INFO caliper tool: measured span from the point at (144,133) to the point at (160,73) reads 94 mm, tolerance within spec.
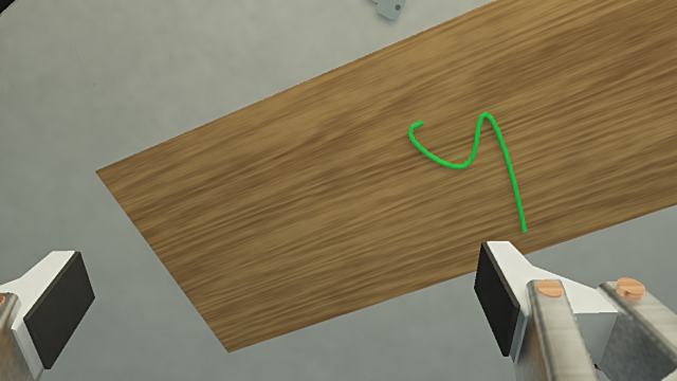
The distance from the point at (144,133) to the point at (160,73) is 94 mm.
